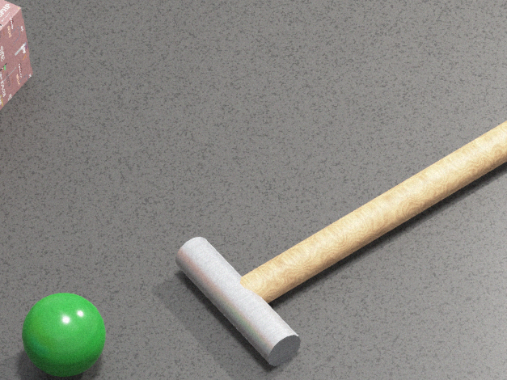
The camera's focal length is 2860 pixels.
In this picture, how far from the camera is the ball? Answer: 1.91 meters
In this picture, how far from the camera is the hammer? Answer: 1.96 meters
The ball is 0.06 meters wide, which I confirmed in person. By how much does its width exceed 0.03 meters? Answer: 0.03 meters
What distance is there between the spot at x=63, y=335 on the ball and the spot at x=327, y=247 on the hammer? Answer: 0.21 meters
